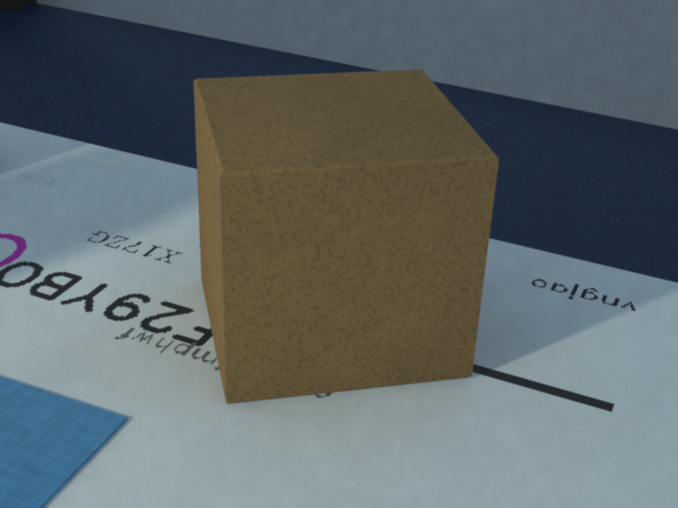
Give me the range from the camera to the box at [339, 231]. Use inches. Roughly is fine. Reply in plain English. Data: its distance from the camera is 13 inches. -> The answer is 13 inches.
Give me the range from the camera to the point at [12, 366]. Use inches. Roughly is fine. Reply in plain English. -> It's 15 inches away.
